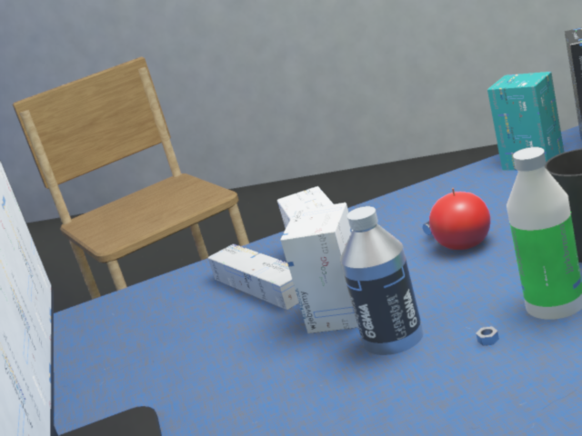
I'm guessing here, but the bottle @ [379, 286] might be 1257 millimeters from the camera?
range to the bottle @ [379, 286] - 911 millimeters
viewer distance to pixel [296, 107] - 3817 millimeters
